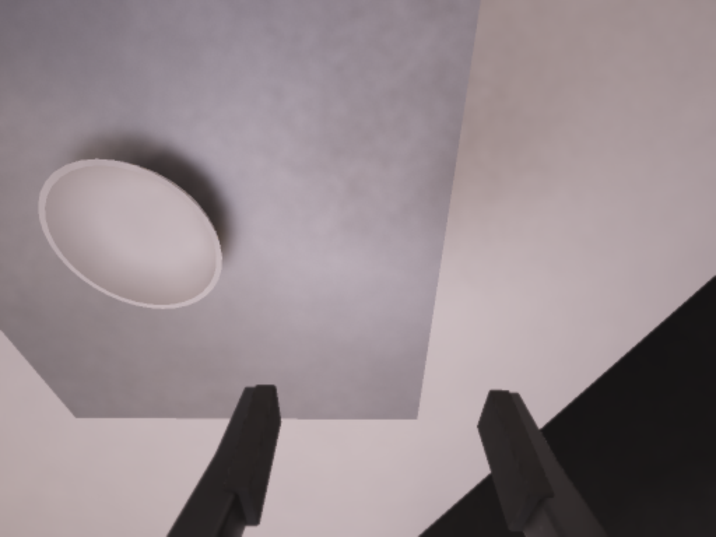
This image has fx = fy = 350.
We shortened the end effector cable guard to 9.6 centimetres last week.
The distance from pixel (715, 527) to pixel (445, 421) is 26.6 centimetres.
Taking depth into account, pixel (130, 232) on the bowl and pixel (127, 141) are 5.3 centimetres apart.
